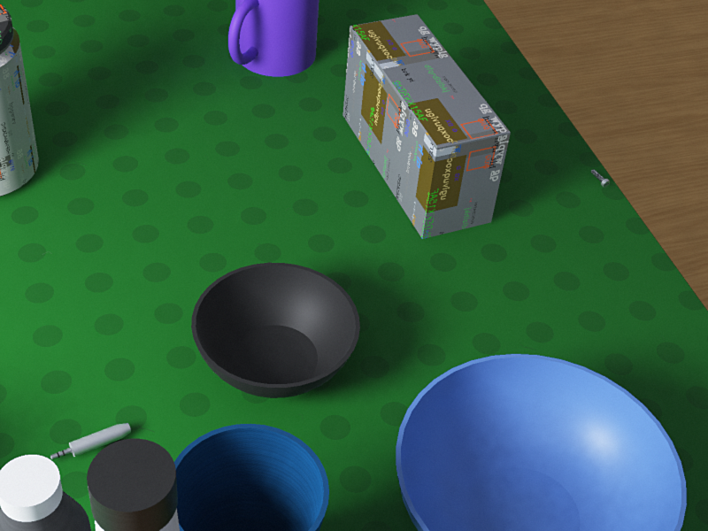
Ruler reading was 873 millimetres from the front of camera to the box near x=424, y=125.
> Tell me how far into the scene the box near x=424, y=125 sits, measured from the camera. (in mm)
873
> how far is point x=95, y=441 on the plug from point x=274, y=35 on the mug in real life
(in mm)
440
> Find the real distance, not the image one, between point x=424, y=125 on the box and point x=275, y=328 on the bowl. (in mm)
193
